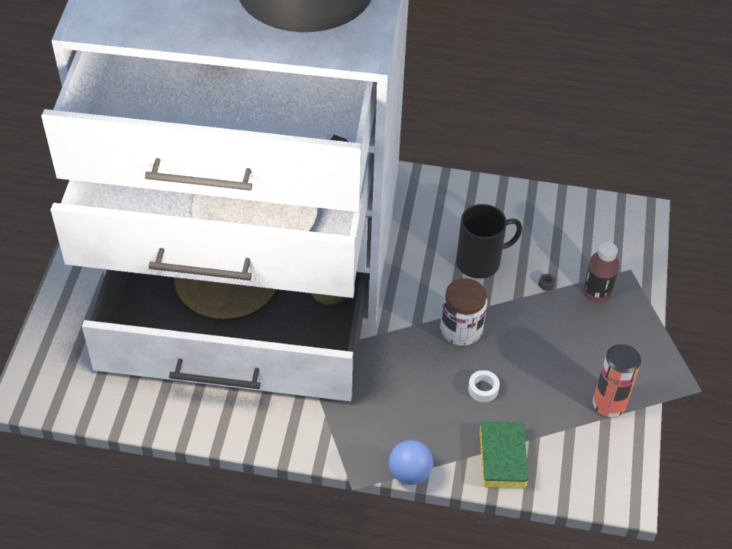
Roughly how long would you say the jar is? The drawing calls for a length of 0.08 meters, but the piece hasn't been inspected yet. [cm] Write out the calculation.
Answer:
Depth ≈ 207.6 cm
Edge pixels: (458, 345), (468, 278)
Apparent size = √((468 - 458)² + (345 - 278)²) = 68 px
Focal length ≈ 1280 px
True size = depth × apparent size / focal length = 207.6 × 68 / 1280 = 11.0 cm
